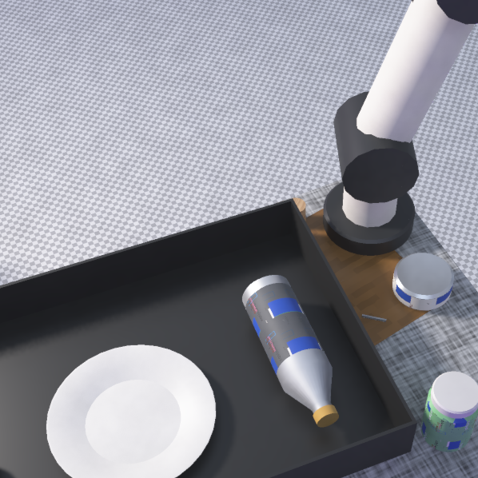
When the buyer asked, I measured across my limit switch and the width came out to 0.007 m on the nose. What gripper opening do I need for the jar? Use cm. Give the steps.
Depth ≈ 105.6 cm
Endpoints: (426, 405), (476, 418)
Size in pixels = √((476 - 426)² + (418 - 405)²) = 52 px
Focal length ≈ 880 px
Real size = depth × size in pixels / focal length = 105.6 × 52 / 880 = 6.2 cm
